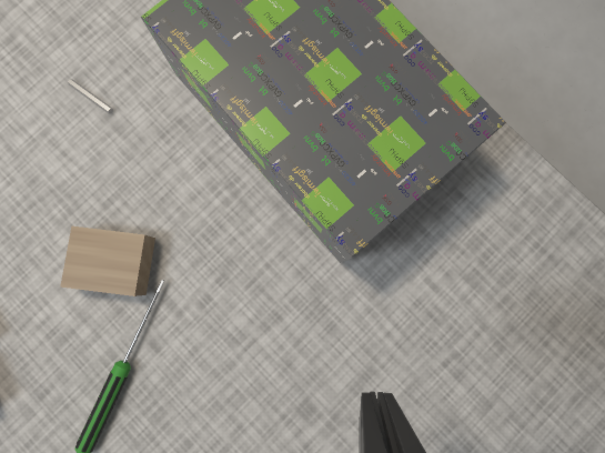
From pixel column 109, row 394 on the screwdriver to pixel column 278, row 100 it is 0.257 m.
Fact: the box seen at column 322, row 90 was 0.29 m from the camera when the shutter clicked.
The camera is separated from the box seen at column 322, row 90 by 0.29 m.
